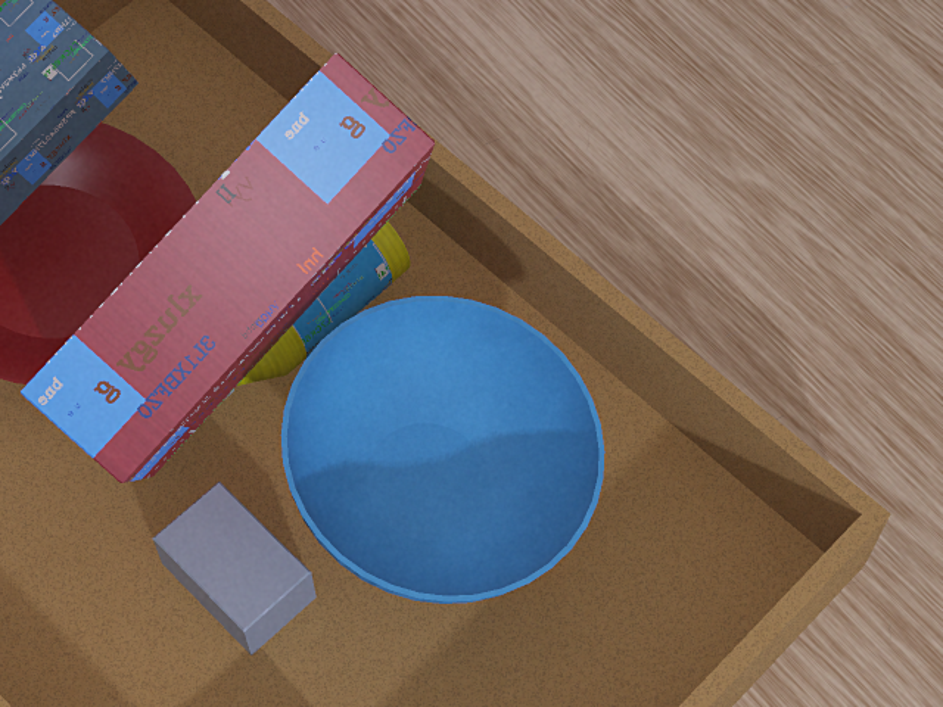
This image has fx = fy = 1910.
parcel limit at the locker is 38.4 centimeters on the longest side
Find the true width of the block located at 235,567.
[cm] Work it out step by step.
Depth: about 103.2 cm
Edges: (199, 601), (271, 532)
Size in pixels = sqrt((271 - 199)^2 + (601 - 532)^2) = 100 px
Real size = depth * size in pixels / focal length = 103.2 * 100 / 1910 = 5.4 cm
